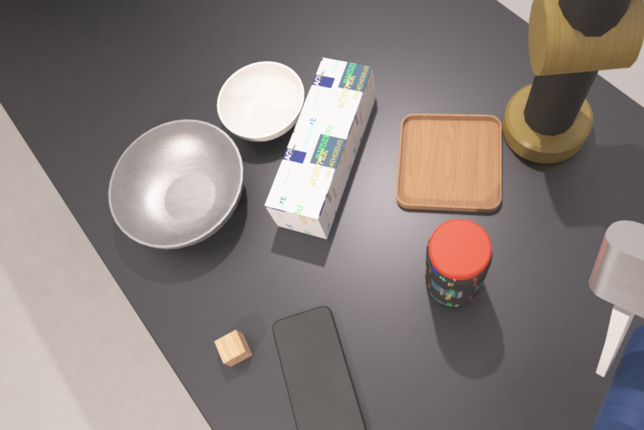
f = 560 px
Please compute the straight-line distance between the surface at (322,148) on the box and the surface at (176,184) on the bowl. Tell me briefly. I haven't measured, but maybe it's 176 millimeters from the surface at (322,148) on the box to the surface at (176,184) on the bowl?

Roughly 226 millimeters in a straight line.

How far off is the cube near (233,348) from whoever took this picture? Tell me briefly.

Close to 652 millimeters.

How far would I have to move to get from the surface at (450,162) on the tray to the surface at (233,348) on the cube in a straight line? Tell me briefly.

approx 357 millimeters

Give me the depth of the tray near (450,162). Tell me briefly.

I'd say 724 millimeters.

